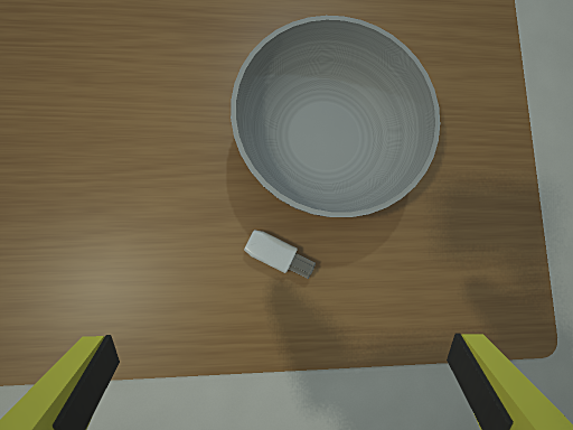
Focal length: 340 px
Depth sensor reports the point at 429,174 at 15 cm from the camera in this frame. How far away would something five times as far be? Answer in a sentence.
That comes to 75 cm.
